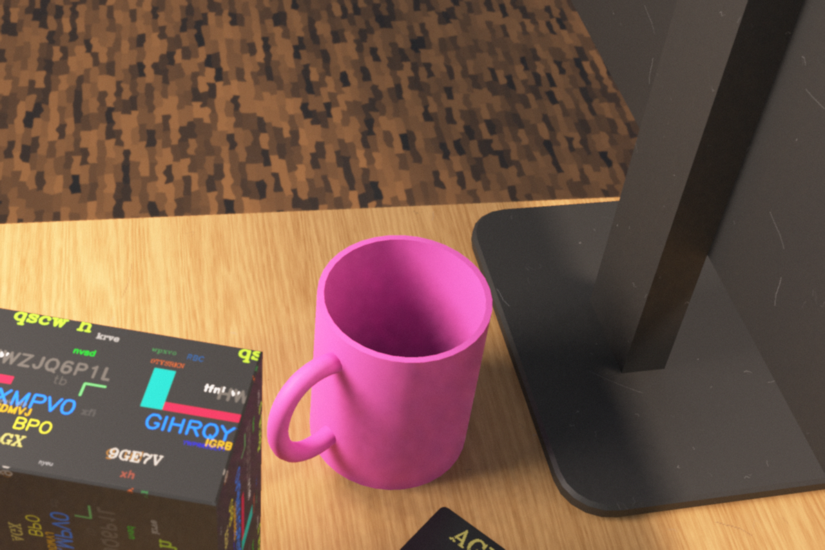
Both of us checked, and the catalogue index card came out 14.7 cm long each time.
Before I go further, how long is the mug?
12.5 cm
